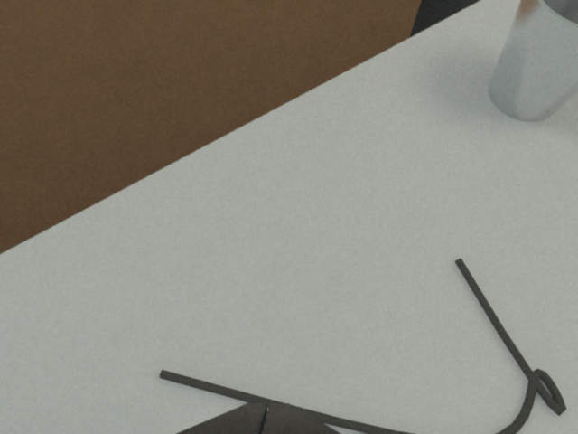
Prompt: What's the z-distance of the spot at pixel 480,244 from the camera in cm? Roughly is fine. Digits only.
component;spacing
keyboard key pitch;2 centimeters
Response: 31

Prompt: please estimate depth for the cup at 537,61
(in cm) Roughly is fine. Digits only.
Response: 31

